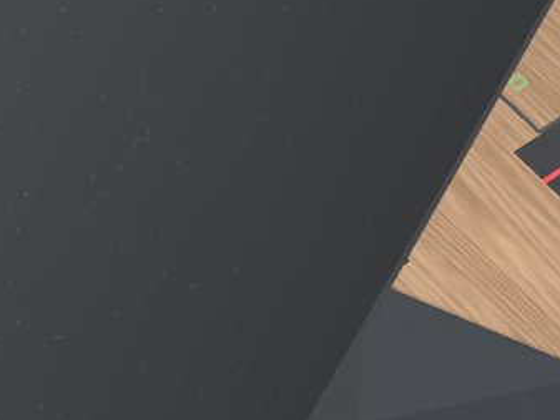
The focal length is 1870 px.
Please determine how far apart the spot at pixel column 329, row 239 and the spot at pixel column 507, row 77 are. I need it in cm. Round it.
18 cm or so.
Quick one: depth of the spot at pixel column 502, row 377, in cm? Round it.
I'd estimate 79 cm.
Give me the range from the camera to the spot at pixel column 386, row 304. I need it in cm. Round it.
81 cm, roughly.
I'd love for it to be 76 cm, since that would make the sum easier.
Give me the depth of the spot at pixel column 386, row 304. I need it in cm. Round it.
The depth is 81 cm.
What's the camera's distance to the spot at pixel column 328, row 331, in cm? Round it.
That's 60 cm.
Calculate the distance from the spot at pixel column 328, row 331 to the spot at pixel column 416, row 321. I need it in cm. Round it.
Somewhere around 21 cm.
